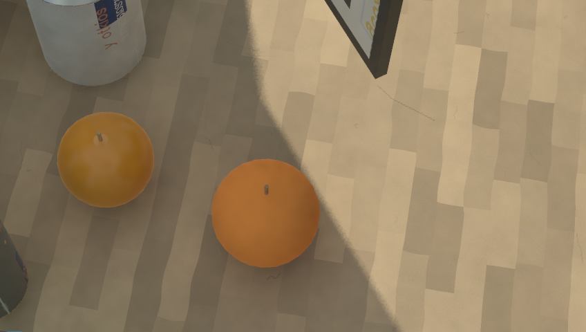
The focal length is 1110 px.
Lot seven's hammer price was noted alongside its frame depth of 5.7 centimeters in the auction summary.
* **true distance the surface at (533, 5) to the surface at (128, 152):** 32.8 centimeters
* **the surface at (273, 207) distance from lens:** 68 centimeters
